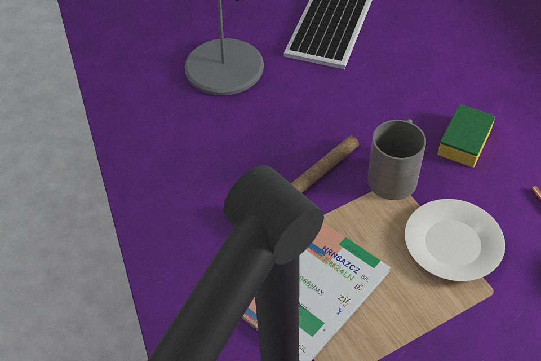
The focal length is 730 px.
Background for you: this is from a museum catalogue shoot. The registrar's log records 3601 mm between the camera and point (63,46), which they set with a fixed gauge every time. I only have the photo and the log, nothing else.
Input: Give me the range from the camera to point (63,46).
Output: 3601 mm
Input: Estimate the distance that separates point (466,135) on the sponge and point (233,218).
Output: Around 1093 mm
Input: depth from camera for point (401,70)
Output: Around 1885 mm
